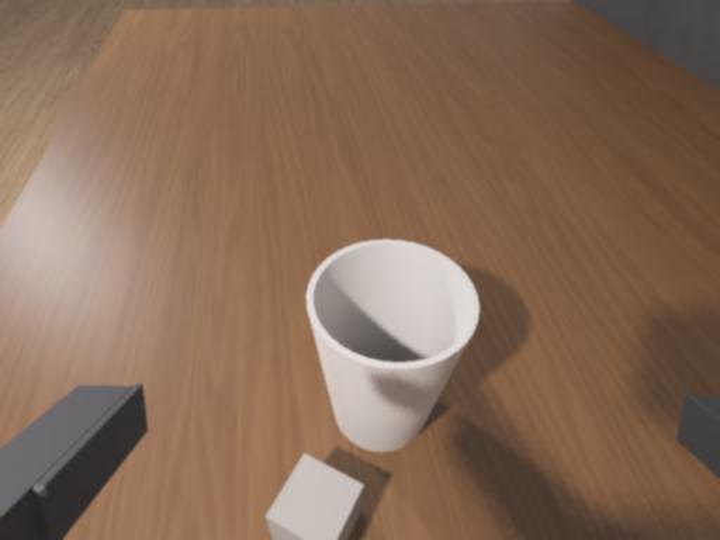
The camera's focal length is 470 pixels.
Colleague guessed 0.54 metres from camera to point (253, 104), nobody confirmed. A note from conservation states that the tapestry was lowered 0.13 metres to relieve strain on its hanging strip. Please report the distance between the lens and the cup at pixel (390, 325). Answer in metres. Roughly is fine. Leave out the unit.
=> 0.3
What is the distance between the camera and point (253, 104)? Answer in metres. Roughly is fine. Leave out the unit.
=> 0.62
